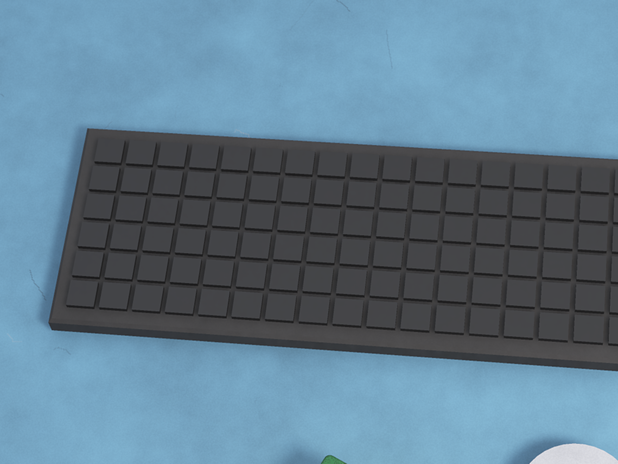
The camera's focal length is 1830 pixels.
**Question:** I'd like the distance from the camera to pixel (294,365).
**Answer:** The depth is 102.5 cm.

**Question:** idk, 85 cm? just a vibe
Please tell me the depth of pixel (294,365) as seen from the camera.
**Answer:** Around 102.5 cm.

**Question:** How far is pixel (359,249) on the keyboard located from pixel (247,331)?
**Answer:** Roughly 8 cm.

